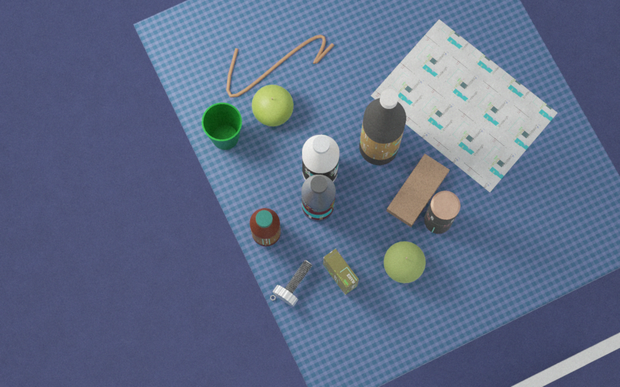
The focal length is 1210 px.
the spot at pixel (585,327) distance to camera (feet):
10.4
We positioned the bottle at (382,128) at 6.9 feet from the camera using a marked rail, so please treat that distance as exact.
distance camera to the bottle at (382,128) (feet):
6.9
